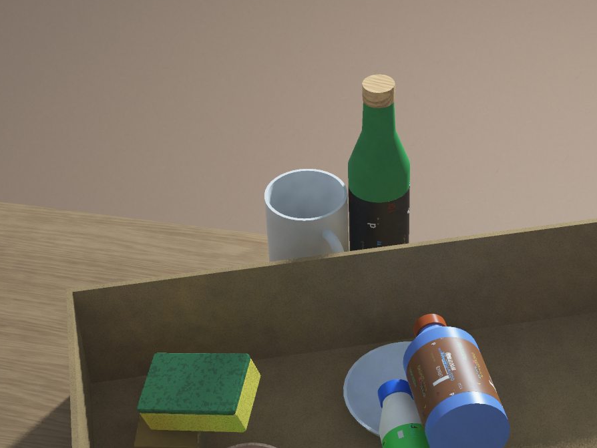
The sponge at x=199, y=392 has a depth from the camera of 1.151 meters.
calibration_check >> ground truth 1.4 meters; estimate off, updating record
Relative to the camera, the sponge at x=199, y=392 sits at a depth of 1.4 meters.
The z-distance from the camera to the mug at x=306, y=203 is 1.682 meters.
